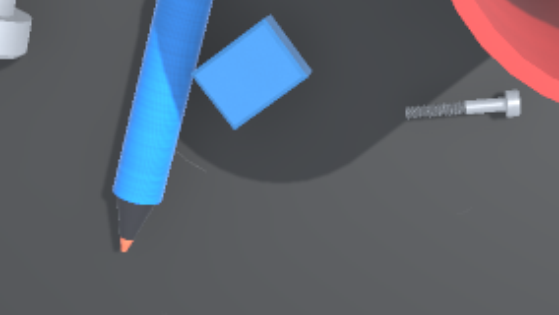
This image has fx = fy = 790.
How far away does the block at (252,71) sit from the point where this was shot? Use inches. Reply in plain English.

About 8.7 in.

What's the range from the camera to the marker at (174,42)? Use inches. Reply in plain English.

That's 8.8 in.

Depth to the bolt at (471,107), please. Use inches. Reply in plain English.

I'd estimate 8.8 in.

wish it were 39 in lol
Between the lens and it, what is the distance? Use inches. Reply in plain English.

Around 8.8 in.

